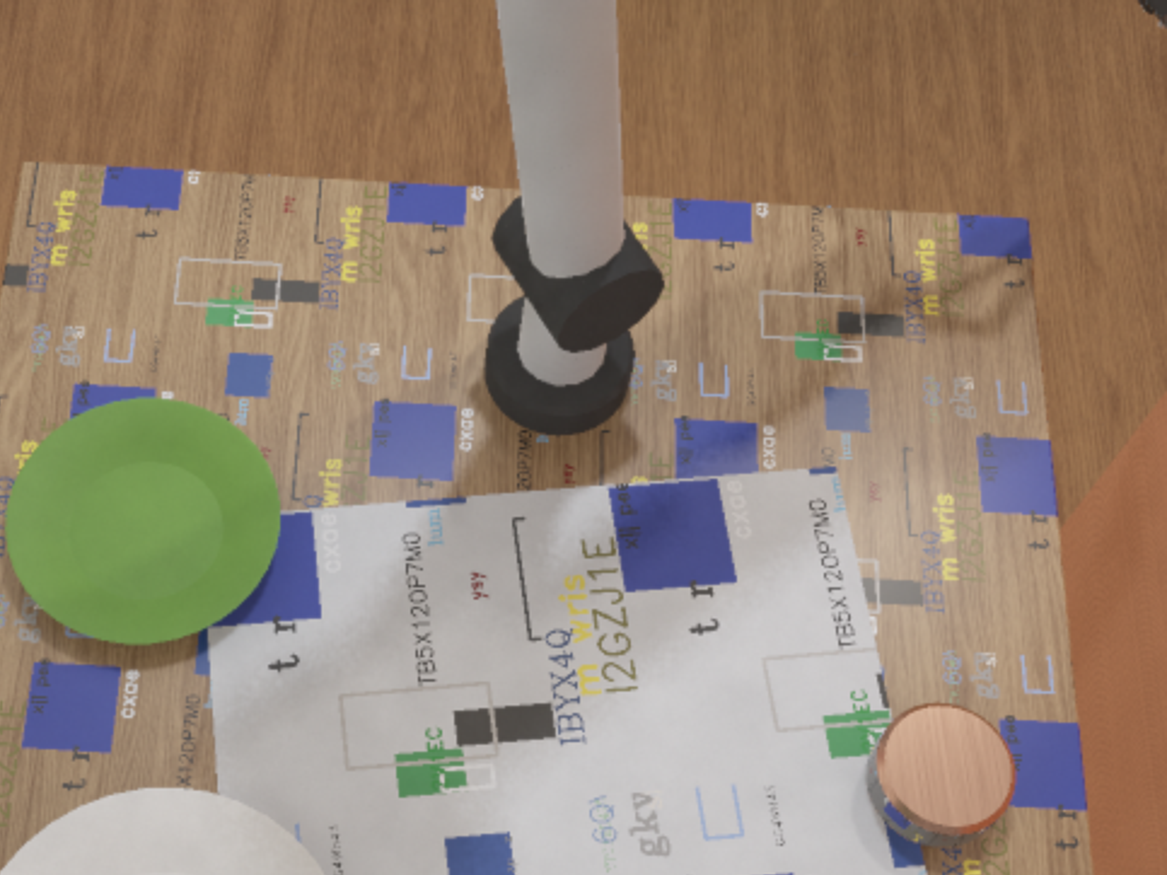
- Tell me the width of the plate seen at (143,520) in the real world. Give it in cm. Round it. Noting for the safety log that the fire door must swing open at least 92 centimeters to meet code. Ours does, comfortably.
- 18 centimeters
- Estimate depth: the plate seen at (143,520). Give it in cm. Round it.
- 125 centimeters
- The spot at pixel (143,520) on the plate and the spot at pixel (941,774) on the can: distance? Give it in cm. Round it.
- 53 centimeters
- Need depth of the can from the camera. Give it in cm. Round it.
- 115 centimeters
